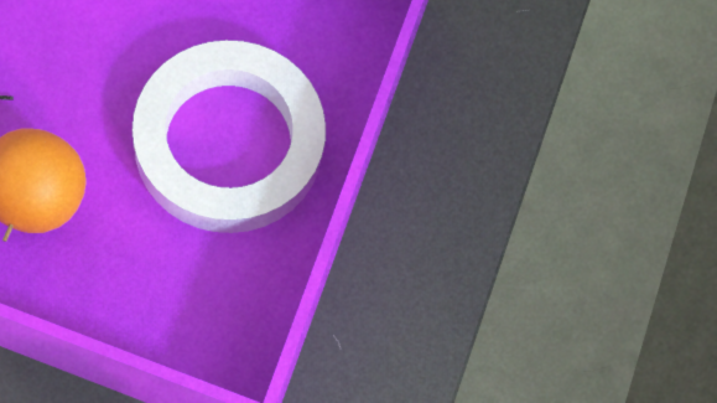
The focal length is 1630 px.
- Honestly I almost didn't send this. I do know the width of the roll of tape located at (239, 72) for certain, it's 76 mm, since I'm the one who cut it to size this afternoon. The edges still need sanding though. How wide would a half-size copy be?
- 38 mm
